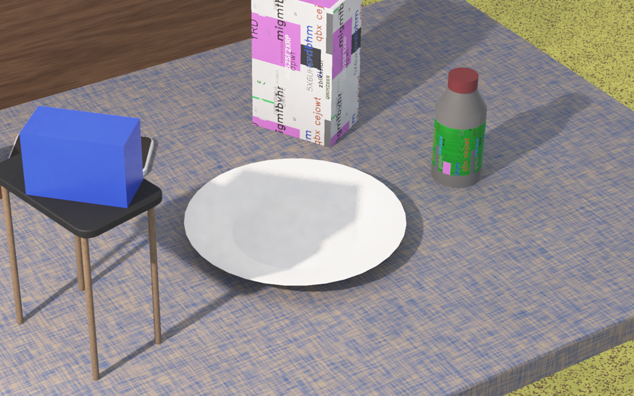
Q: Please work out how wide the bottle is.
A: Approx. 0.05 m.
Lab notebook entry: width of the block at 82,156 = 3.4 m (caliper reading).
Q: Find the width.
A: I think there's been a mix-up: it looks like 0.1 m, not 3.4 m.
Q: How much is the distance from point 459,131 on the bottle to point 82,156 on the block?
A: Approx. 0.45 m.
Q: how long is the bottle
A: Approx. 0.13 m.
